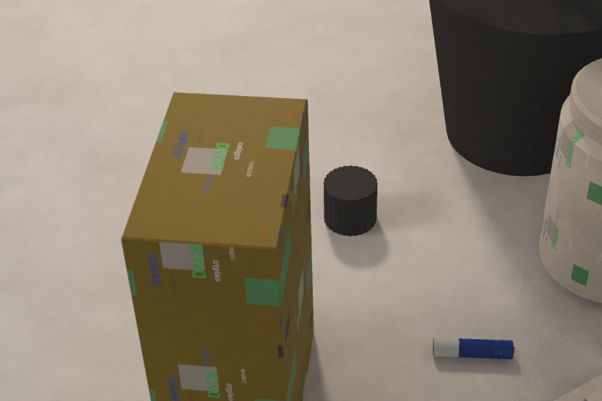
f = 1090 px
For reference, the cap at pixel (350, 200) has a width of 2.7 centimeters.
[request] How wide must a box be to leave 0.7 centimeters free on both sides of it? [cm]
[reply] 4.1 centimeters
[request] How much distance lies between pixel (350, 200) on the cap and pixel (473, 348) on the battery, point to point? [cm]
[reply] approximately 10 centimeters
